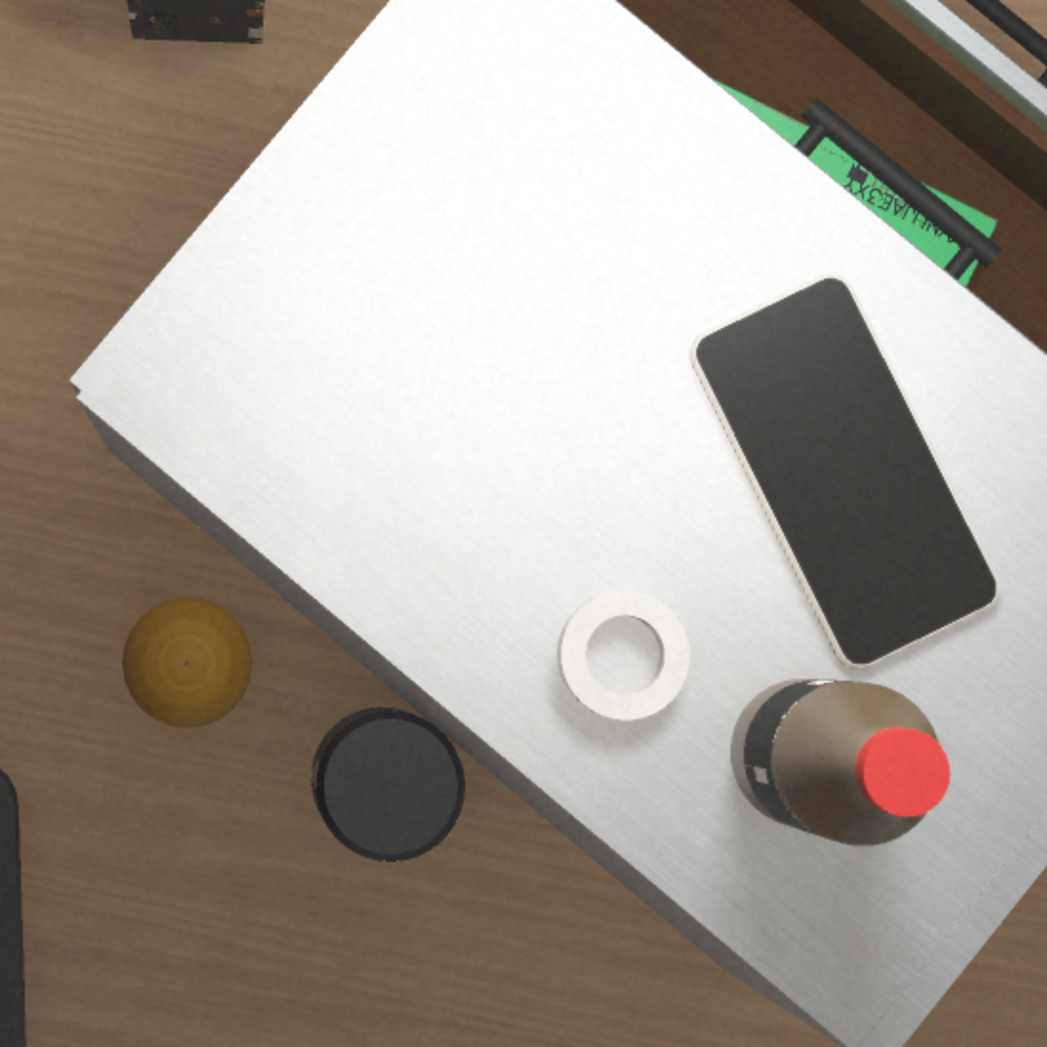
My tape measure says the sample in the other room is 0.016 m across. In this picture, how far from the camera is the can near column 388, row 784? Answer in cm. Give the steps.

Actual span ≈ 7.5 cm
Edge pixels: (311, 784), (464, 784)
Span in the image = 464 - 311 = 153 px
Focal length ≈ 3730 px
Depth = focal length · actual span / span in the image = 3730 · 7.5 / 153 = 182.8 cm
